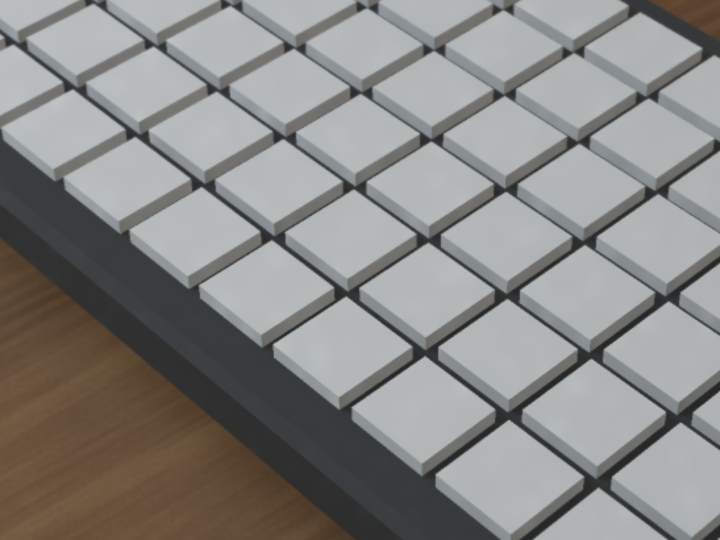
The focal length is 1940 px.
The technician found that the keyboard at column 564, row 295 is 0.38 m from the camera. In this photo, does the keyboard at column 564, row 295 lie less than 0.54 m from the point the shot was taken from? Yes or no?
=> Yes.
